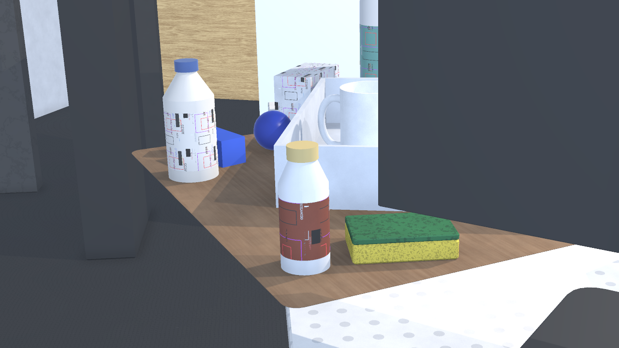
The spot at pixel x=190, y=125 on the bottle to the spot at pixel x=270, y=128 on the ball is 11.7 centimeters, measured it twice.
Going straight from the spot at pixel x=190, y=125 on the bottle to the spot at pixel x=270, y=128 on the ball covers 11.7 centimeters.
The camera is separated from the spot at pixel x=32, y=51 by 307.7 centimeters.
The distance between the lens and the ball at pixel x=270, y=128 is 89.1 centimeters.
